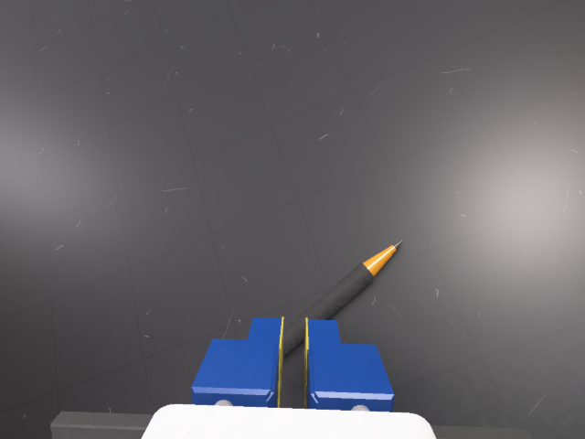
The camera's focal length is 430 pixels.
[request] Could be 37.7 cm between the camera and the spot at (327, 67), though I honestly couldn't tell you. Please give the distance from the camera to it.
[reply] 25.4 cm.
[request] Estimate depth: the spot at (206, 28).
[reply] 29 cm.
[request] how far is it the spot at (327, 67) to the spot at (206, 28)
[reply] 9.5 cm.
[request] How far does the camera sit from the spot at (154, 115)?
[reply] 27.5 cm.
